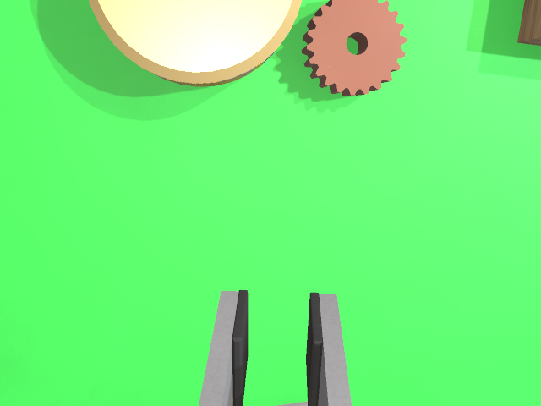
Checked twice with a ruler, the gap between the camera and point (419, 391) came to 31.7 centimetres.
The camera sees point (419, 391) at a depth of 31.7 centimetres.
